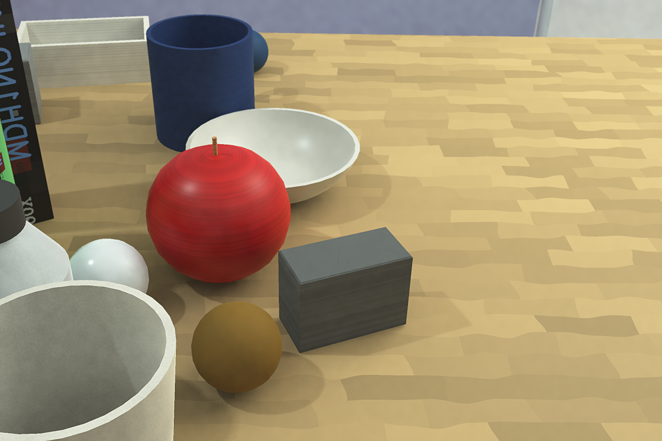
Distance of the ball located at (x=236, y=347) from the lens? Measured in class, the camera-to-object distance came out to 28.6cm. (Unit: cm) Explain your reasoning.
Distance ≈ 28.6 cm, as given
Answer: 28.6 cm
